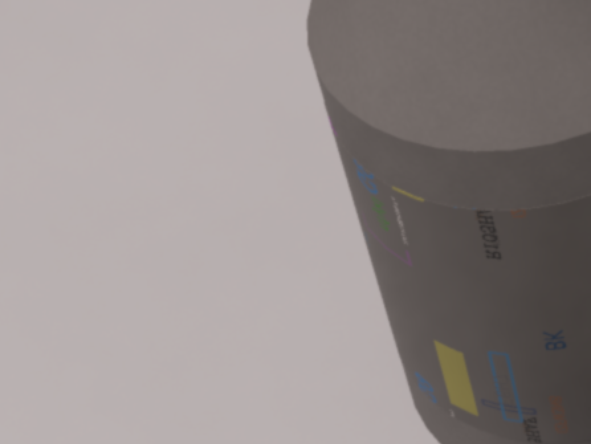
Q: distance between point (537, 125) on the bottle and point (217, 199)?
Around 13.5 cm.
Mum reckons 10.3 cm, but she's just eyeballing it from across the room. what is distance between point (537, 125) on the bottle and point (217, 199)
Around 13.5 cm.
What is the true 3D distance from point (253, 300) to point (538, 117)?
Around 11.8 cm.
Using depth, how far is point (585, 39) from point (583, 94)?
Around 0.7 cm.
